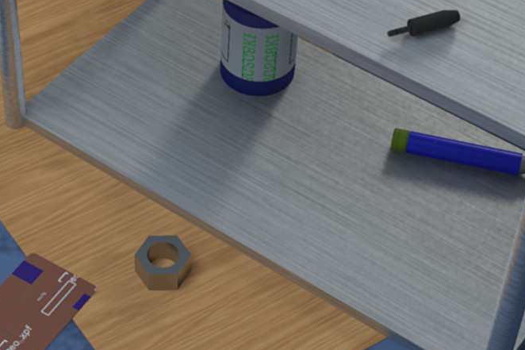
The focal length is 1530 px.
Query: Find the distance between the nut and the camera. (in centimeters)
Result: Approximately 100.4 cm
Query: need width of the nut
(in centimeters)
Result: Approximately 3.6 cm
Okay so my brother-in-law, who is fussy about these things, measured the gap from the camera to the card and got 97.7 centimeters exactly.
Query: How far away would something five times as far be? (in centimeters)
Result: 488.5 cm
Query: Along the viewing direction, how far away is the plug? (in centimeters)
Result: Approximately 82.9 cm
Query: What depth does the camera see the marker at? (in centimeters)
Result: Approximately 104.5 cm
